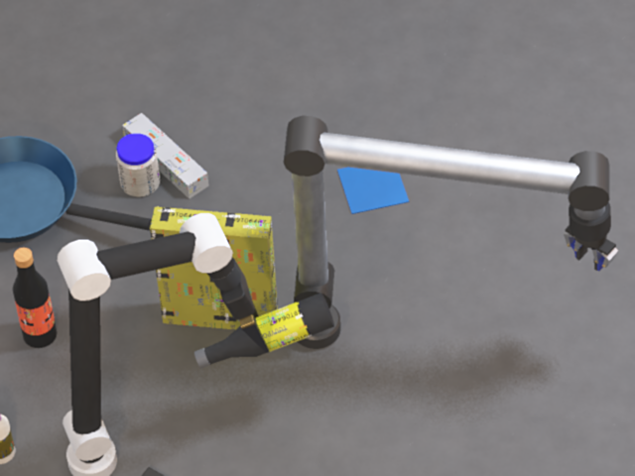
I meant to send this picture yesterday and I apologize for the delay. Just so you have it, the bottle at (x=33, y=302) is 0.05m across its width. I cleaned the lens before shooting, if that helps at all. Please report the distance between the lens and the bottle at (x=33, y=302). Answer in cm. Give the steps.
Physical size = 5.0 cm, as given
Edges: (14, 301), (48, 294)
Size in pixels = √((48 − 14)² + (301 − 294)²) = 35 px
Focal length ≈ 2290 px
Distance from the camera = focal length × physical size / size in pixels = 2290 × 5.0 / 35 = 327.1 cm
